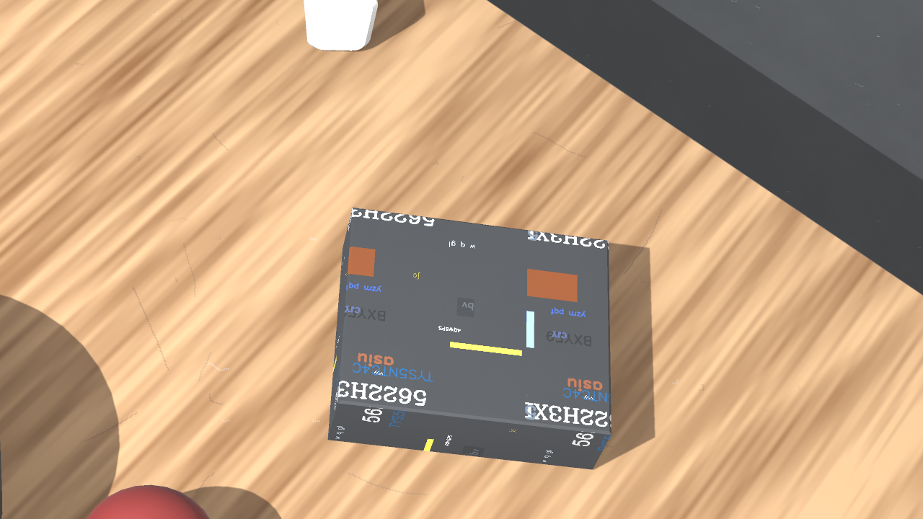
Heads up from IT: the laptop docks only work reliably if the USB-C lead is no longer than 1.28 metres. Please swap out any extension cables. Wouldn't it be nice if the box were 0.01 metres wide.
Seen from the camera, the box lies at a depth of 0.617 metres.
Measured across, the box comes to 0.09 metres.
